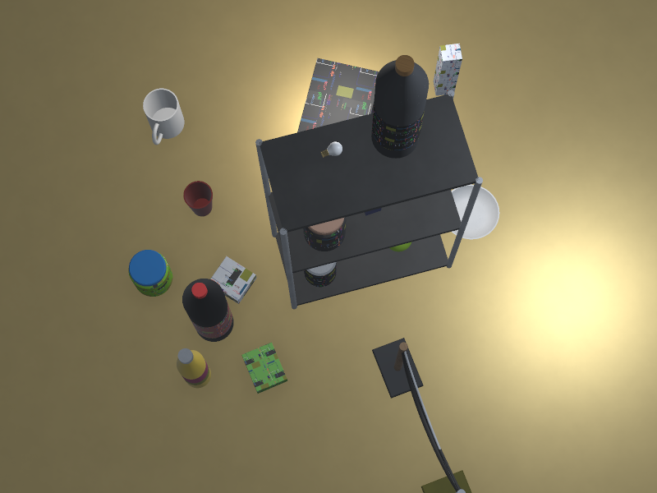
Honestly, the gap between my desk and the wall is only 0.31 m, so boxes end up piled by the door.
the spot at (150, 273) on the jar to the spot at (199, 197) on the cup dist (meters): 0.24
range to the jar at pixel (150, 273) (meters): 2.59
